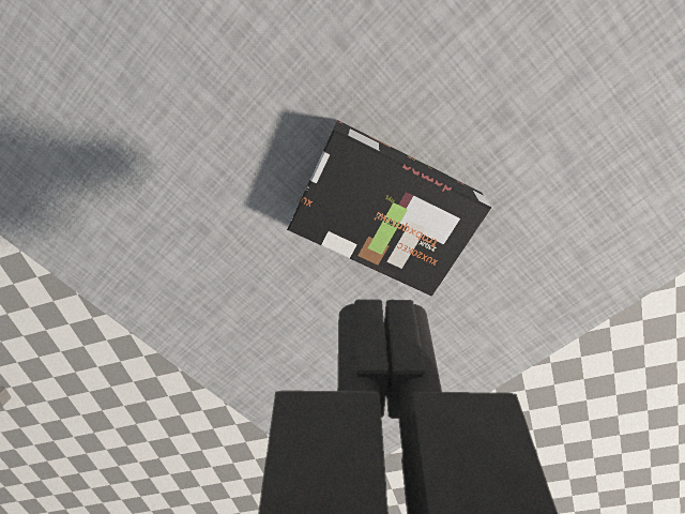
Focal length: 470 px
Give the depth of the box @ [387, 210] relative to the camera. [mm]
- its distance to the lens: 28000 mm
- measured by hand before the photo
Roughly 178 mm. The 28000 mm figure must have the wrong number or unit.
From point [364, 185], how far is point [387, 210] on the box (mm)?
approx 13 mm
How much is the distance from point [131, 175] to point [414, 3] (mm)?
Roughly 133 mm.
